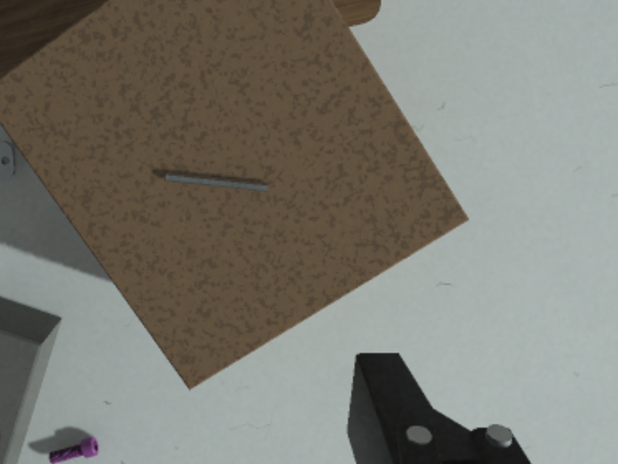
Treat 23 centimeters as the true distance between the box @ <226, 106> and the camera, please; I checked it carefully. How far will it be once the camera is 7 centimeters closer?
16 centimeters.
